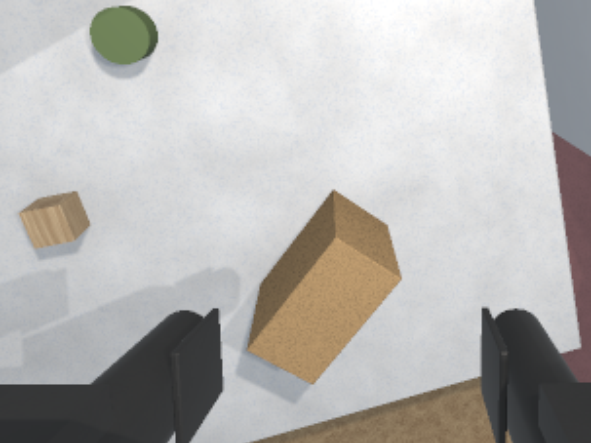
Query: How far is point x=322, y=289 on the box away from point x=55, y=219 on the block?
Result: Point x=322, y=289 on the box and point x=55, y=219 on the block are 20 cm apart.
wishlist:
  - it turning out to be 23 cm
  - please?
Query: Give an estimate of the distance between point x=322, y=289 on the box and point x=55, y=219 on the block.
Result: The 3D distance between point x=322, y=289 on the box and point x=55, y=219 on the block comes to 20 cm.
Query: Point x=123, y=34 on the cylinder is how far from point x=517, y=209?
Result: The Euclidean distance from point x=123, y=34 on the cylinder to point x=517, y=209 measures 32 cm.
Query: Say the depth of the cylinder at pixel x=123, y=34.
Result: The distance between the lens and the cylinder at pixel x=123, y=34 is 37 cm.
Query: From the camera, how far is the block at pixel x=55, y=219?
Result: The distance from the camera to the block at pixel x=55, y=219 is 42 cm.
